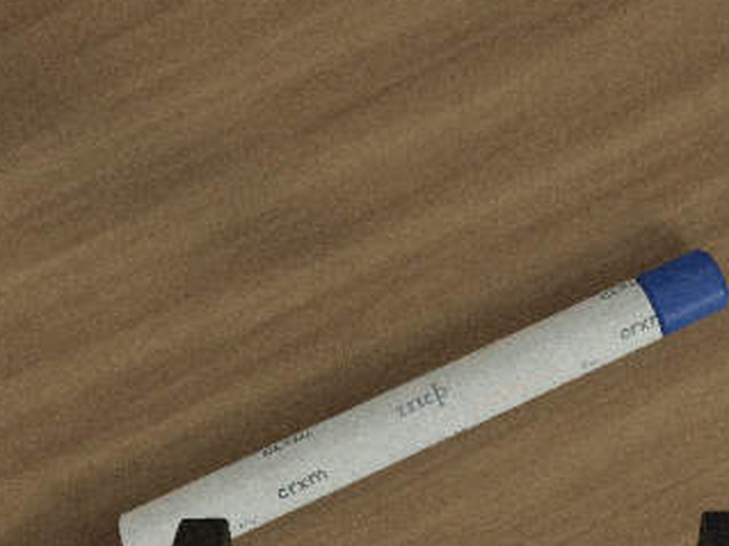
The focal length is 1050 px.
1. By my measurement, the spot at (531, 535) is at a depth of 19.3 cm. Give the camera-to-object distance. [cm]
19.3
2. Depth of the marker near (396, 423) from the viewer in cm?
17.1
